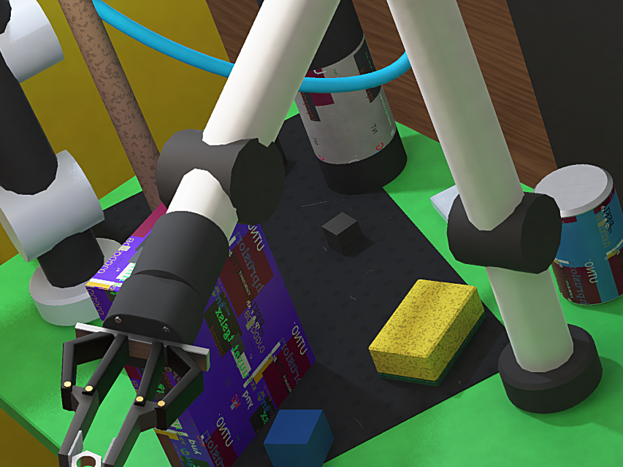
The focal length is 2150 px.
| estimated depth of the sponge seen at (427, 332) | 1.92 meters. |
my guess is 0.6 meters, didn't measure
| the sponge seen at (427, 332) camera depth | 1.92 meters. |
